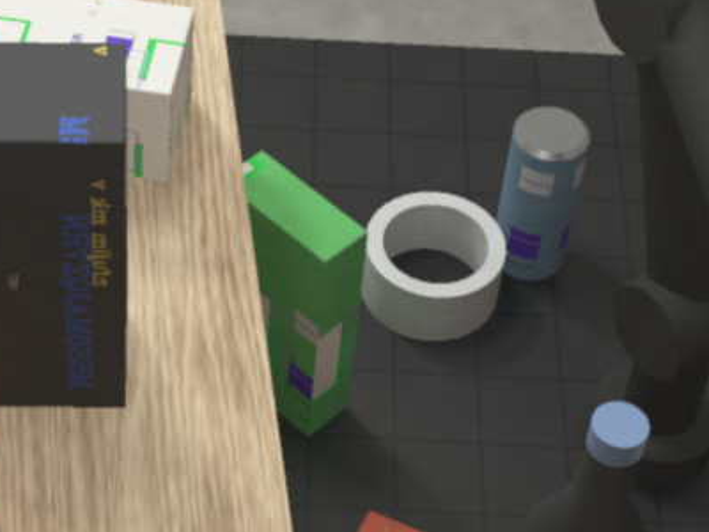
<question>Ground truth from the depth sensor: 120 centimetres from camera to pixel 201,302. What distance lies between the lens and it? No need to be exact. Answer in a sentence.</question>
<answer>No need to estimate: it's 120 centimetres.</answer>
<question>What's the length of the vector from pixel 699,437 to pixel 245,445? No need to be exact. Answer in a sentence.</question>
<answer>It comes to 48 centimetres.</answer>
